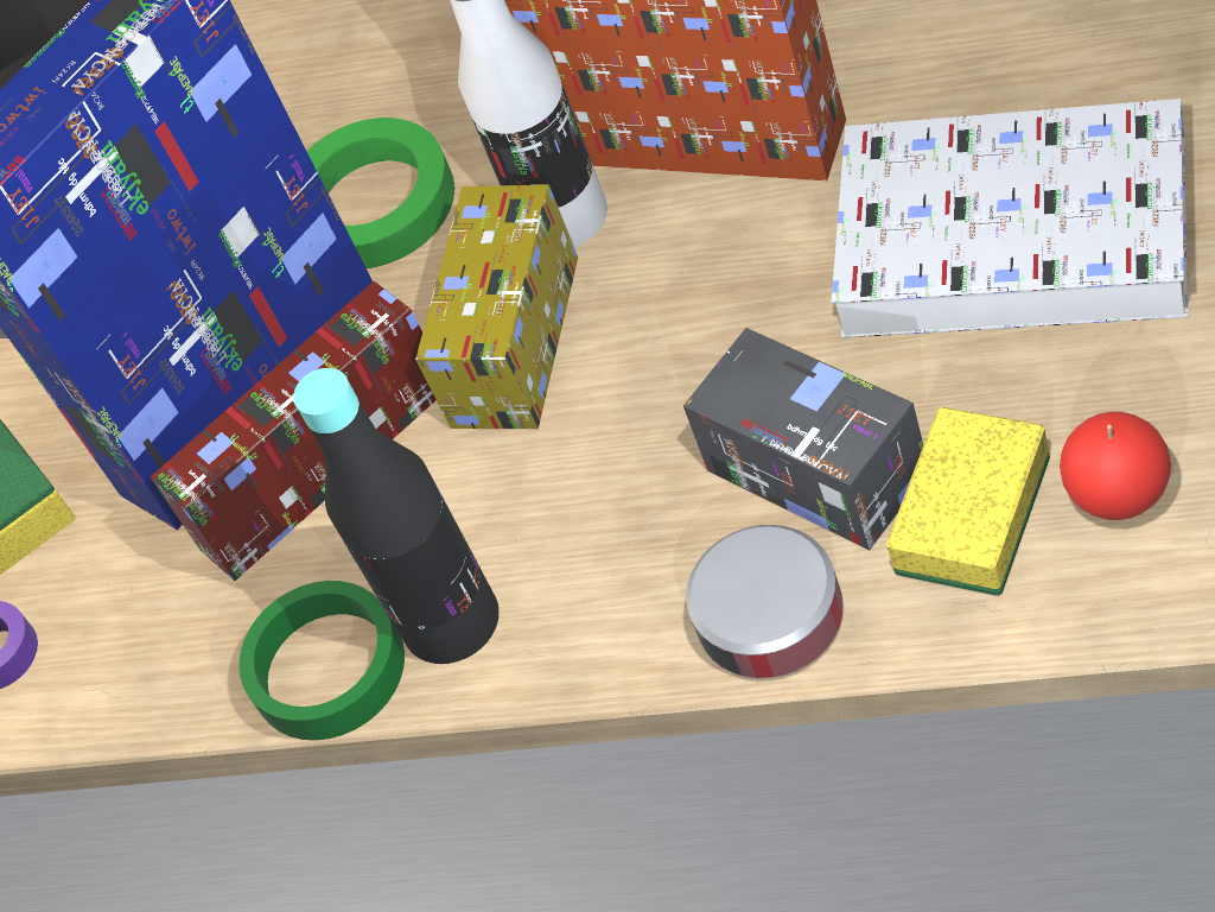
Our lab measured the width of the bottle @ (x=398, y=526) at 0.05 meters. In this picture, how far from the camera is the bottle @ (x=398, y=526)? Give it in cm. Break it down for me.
Actual span ≈ 5.0 cm, as given
Endpoints: (343, 540), (436, 489)
Span in the image = √((436 − 343)² + (540 − 489)²) = 106 px
Focal length ≈ 2550 px
Distance from the camera = focal length × actual span / span in the image = 2550 × 5.0 / 106 = 120.3 cm
